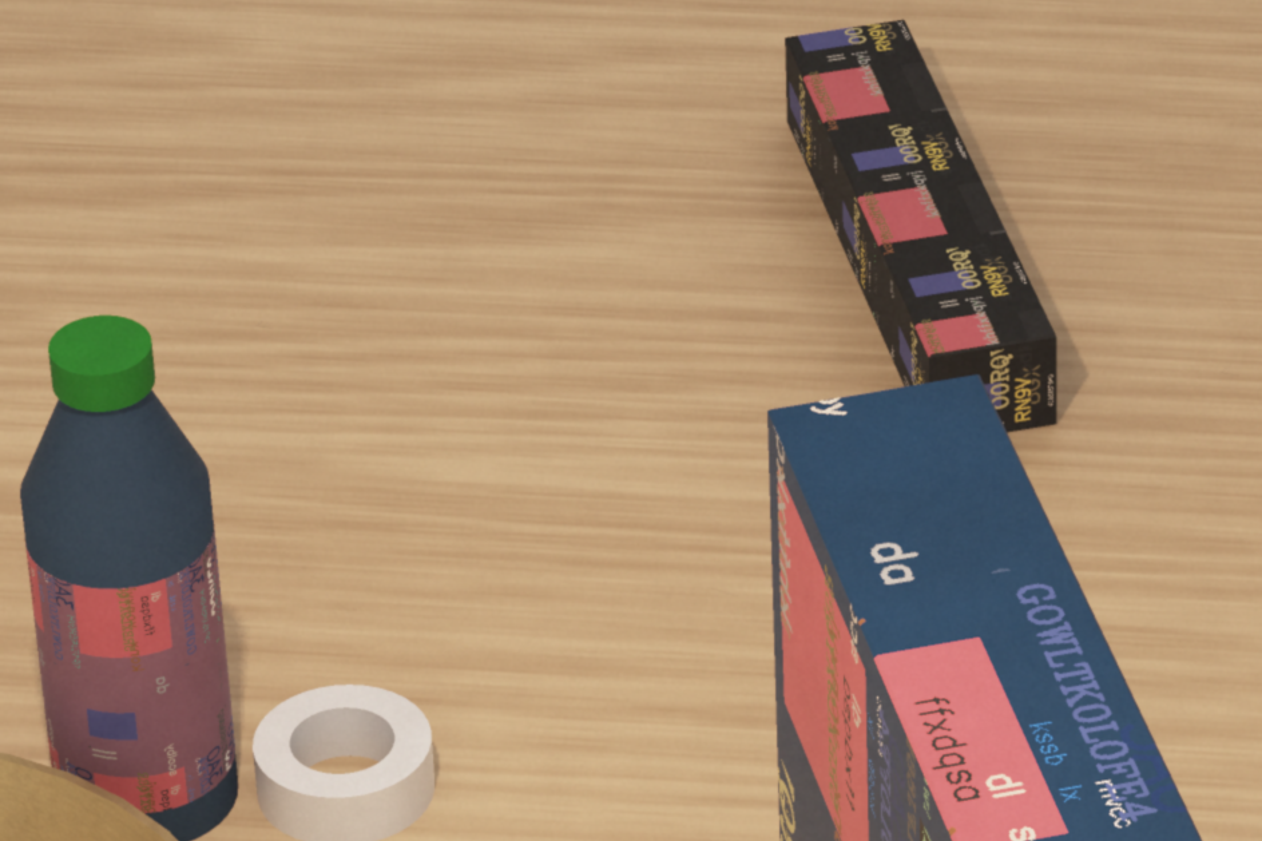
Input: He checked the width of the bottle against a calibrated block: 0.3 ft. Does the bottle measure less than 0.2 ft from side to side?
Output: no
